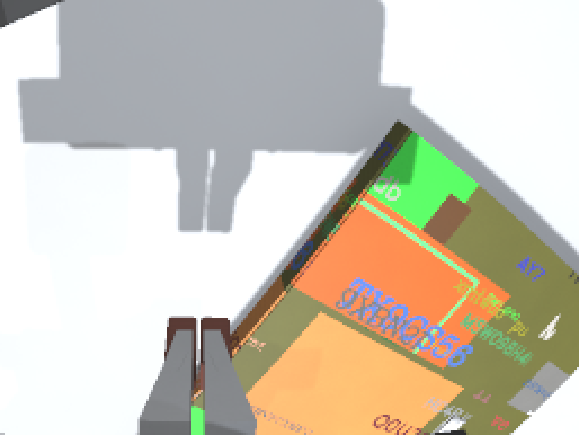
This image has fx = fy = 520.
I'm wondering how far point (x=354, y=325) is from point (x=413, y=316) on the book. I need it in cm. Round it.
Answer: 2 cm
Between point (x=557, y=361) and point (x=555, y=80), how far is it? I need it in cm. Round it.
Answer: 12 cm
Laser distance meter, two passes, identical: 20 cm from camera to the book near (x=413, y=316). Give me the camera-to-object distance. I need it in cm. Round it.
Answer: 20 cm
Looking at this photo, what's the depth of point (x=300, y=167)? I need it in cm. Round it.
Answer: 18 cm
